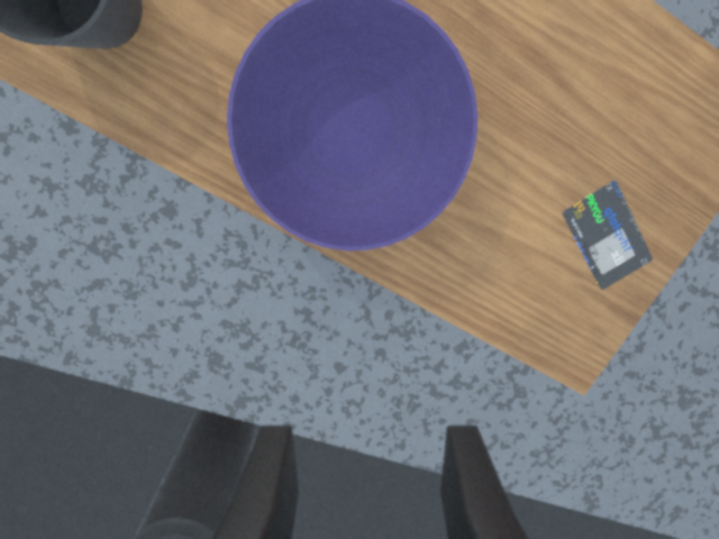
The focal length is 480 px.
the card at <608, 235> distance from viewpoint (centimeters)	43.2
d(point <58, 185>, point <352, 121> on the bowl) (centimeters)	24.3
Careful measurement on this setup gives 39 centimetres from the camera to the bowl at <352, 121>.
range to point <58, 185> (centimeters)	39.1
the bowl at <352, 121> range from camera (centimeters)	39
